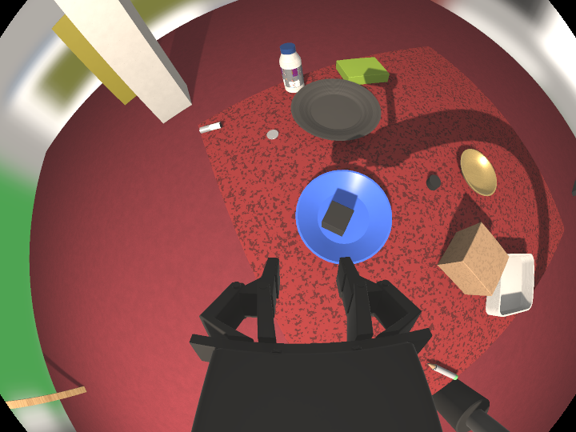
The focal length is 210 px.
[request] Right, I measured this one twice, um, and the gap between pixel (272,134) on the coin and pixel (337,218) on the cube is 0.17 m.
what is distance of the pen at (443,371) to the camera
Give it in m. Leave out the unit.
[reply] 0.171
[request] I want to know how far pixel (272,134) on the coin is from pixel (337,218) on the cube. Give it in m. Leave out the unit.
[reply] 0.17
